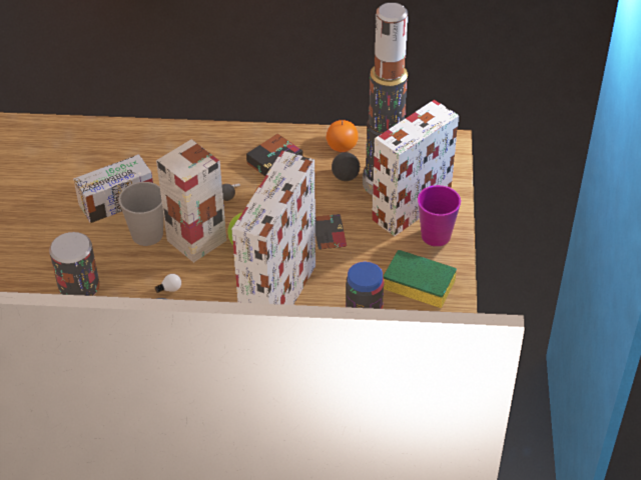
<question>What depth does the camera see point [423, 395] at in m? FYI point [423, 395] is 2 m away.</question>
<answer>That's 2 m.</answer>
